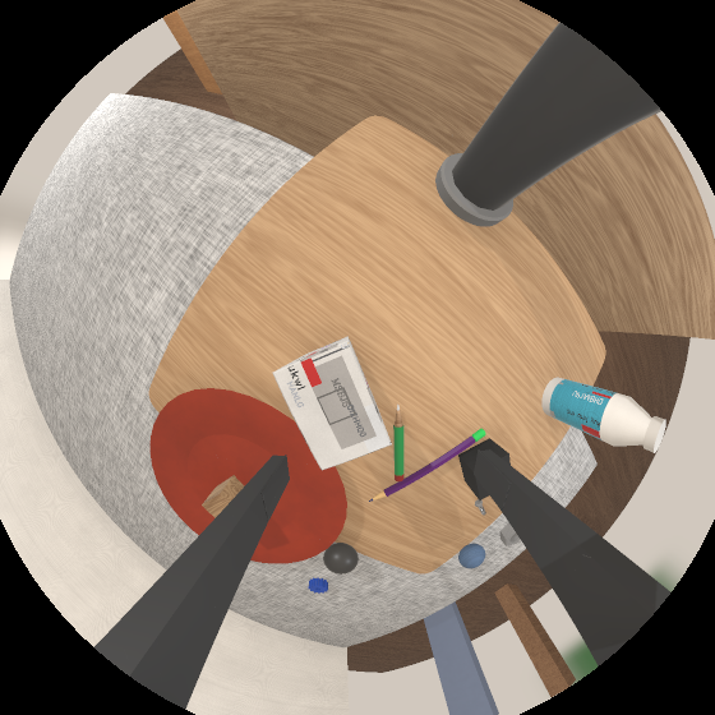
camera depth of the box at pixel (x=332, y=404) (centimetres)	12.4
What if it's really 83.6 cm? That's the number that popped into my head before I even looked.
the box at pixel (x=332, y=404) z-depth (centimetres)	12.4
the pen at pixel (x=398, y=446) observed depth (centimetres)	22.2
